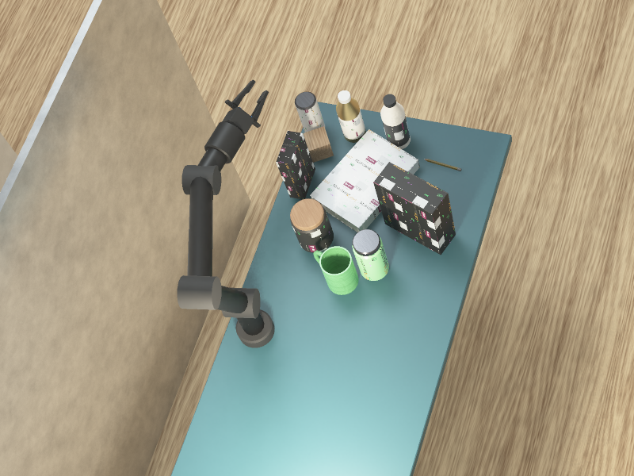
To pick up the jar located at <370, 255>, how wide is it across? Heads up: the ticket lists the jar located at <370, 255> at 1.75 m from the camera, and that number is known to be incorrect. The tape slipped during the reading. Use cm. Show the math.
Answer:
Distance ≈ 277.3 cm
Edge pixels: (356, 259), (384, 250)
Apparent size = √((384 - 356)² + (259 - 250)²) = 29 px
Focal length ≈ 1240 px
Real size = distance × apparent size / focal length = 277.3 × 29 / 1240 = 6.5 cm
